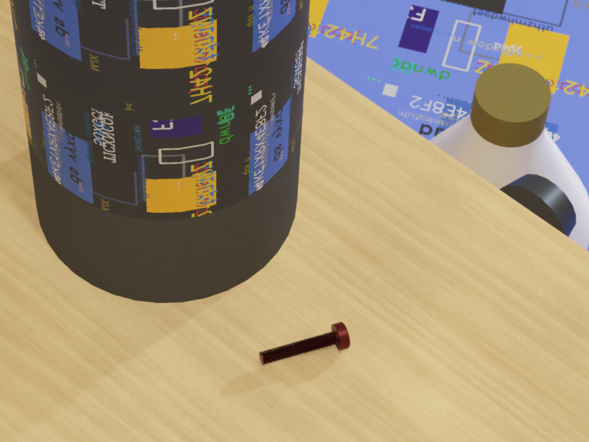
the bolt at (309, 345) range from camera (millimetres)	521
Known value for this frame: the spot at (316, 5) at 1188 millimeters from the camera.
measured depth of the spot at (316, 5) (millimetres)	1188
